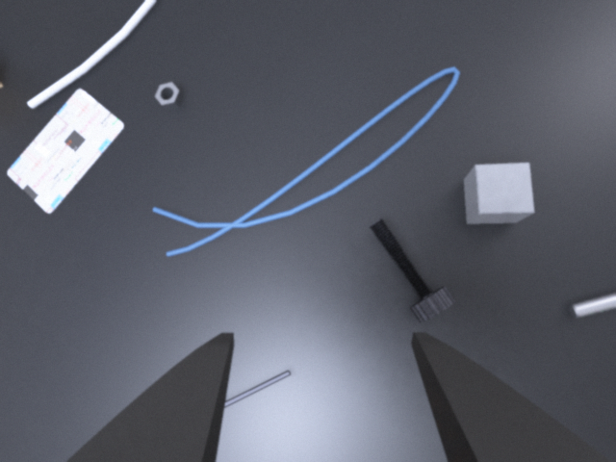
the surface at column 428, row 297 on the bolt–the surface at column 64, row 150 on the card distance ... 280 mm
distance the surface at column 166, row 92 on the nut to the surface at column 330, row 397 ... 240 mm
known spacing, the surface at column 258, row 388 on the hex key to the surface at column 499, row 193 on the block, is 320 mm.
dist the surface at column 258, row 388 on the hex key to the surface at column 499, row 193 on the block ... 320 mm
